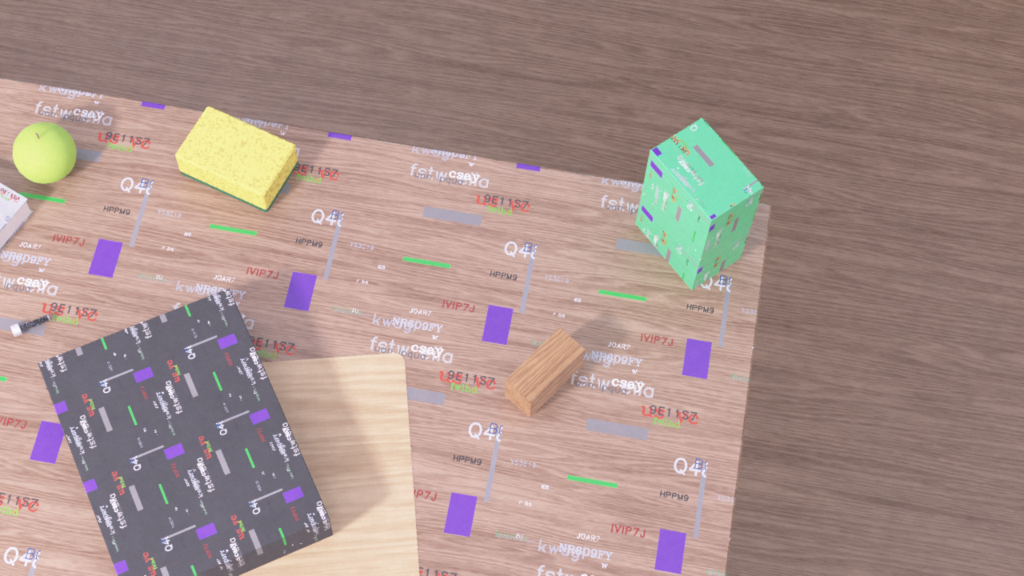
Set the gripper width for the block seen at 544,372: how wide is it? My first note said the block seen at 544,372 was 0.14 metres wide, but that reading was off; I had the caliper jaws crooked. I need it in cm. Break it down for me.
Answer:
Distance from the camera ≈ 170.0 cm
Edge pixels: (529, 357), (559, 387)
Apparent size = √((559 - 529)² + (387 - 357)²) = 42 px
Focal length ≈ 1720 px
Real size = distance from the camera · apparent size / focal length = 170.0 · 42 / 1720 = 4.2 cm
